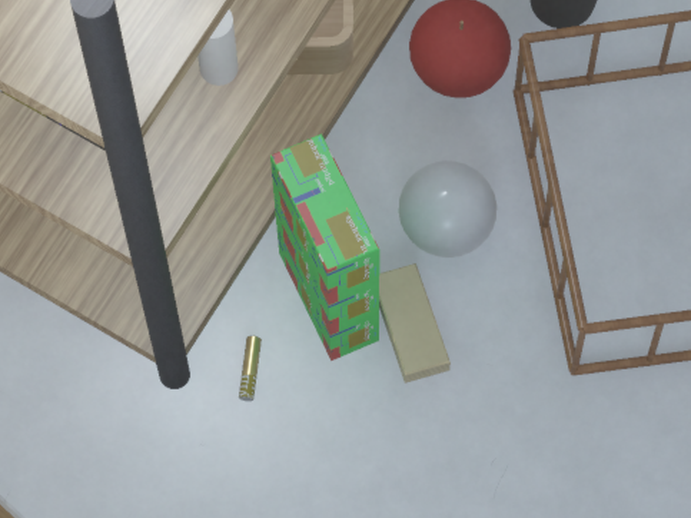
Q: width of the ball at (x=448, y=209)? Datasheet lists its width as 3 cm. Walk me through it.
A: Real span = 3.0 cm (from the question)
There's nothing to calculate: the width is 3.0 cm.
